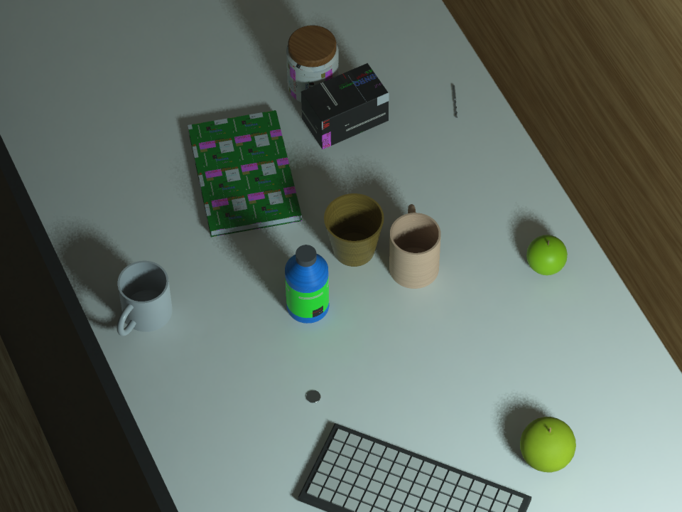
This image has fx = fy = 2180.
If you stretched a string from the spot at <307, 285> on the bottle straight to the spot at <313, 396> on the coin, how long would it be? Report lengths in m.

0.16

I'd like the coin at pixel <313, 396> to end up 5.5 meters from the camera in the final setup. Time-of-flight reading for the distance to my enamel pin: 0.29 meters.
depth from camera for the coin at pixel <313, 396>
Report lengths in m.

3.16

